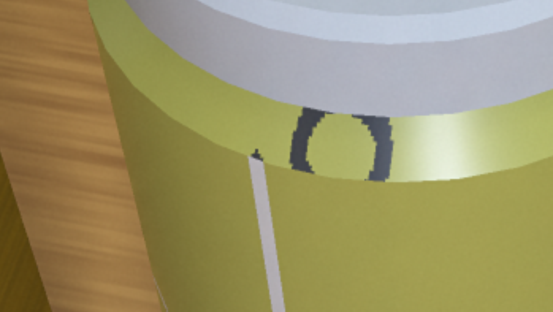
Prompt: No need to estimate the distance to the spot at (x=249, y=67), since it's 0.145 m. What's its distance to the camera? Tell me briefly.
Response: 0.145 m from the camera.

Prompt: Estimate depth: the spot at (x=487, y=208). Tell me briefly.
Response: 0.15 m.

